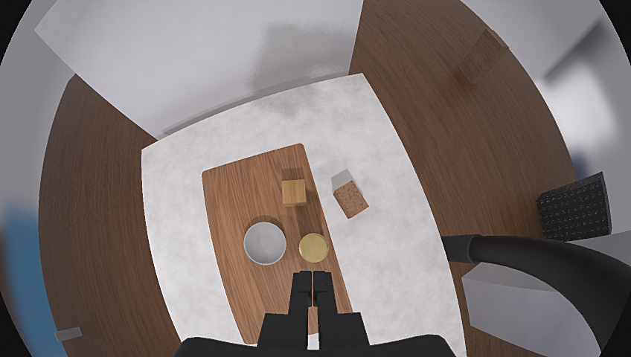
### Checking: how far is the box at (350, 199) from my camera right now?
45.7 cm.

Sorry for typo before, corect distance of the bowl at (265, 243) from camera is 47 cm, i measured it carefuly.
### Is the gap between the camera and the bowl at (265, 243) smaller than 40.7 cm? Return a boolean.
False

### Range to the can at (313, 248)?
34.7 cm.

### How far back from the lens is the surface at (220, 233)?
47.7 cm.

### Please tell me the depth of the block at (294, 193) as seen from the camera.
45.6 cm.

